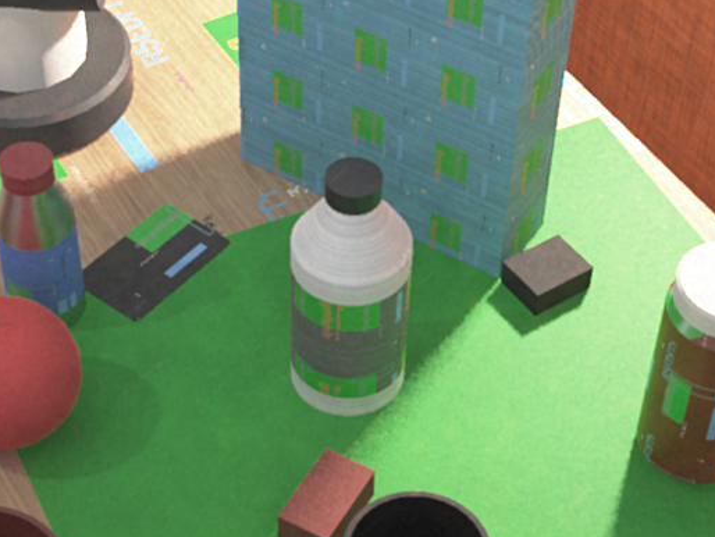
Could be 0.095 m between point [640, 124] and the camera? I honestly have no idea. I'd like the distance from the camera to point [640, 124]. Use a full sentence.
Point [640, 124] sits 1.593 m from the camera.

